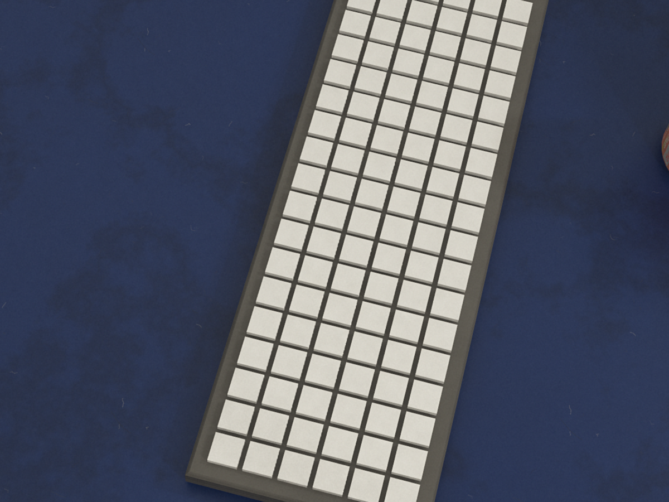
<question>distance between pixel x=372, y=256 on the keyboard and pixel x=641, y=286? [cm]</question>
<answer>15.8</answer>
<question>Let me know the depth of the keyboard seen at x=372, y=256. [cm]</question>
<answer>82.5</answer>
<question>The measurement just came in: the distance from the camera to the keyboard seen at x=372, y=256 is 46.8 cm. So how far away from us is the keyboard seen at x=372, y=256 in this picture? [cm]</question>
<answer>46.8</answer>
